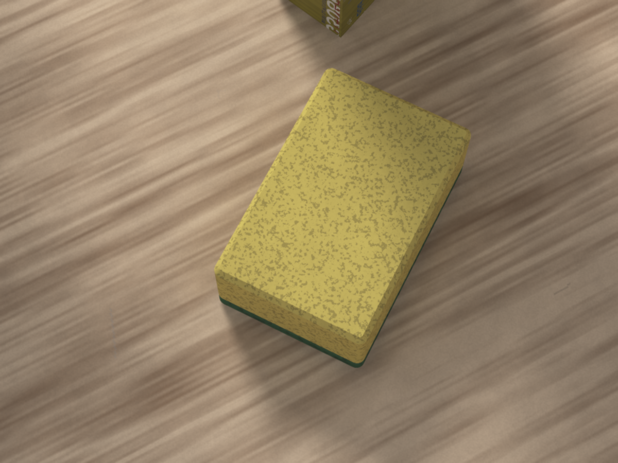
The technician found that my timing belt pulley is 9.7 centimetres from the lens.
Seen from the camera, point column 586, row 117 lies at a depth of 57.3 centimetres.
